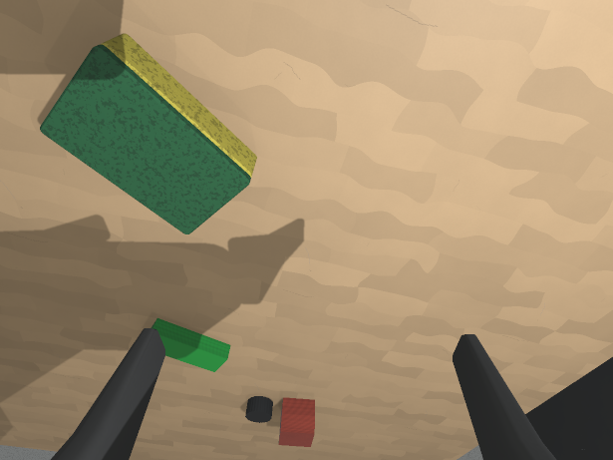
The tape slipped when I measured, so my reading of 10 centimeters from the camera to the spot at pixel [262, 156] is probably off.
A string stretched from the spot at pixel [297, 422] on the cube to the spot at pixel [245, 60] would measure 35.3 centimeters.
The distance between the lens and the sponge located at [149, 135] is 17.1 centimeters.
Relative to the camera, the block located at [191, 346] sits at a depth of 31.1 centimeters.
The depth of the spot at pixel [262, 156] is 21 centimeters.
